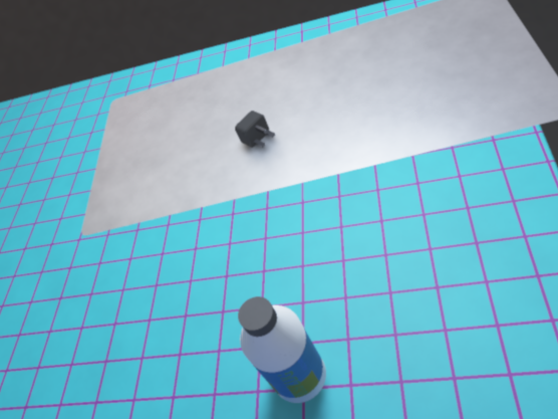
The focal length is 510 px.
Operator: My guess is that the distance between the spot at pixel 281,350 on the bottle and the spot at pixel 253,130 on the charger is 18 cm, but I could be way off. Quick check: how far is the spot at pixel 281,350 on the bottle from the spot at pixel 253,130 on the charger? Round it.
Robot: 38 cm.
